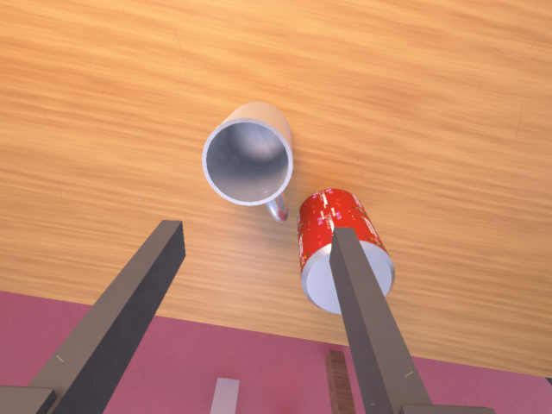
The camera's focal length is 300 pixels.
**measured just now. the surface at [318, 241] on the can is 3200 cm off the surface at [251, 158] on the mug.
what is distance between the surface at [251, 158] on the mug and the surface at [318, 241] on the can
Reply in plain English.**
About 11.6 cm, going by the photo. Is 3200 cm a typo?

